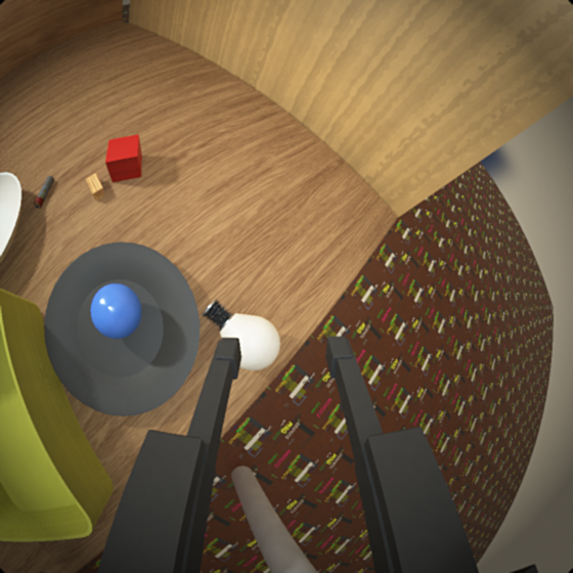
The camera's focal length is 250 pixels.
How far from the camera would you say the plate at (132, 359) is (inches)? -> 9.1 in
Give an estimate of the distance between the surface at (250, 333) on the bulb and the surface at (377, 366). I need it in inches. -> 42.6 in
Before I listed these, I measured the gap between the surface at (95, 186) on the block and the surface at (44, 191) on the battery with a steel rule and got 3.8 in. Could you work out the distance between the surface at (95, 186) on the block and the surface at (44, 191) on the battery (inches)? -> 3.8 in
